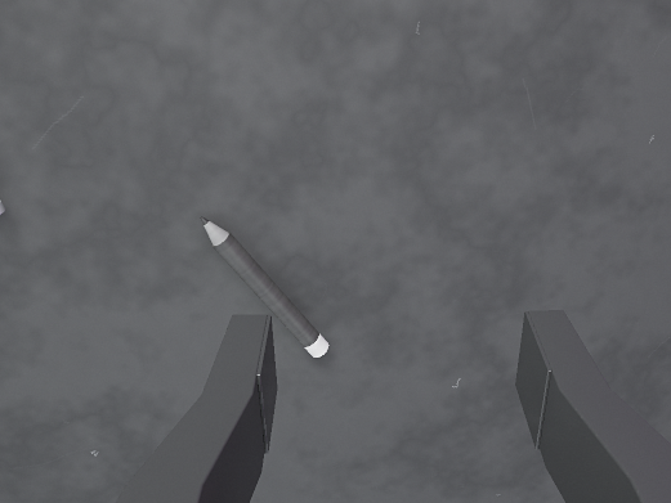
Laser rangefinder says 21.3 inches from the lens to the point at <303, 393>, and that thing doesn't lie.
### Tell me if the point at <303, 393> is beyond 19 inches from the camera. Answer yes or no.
yes

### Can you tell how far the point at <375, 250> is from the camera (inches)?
Depth: 19.1 inches.

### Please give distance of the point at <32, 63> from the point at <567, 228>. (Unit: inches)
Straight line: 14.3 inches.

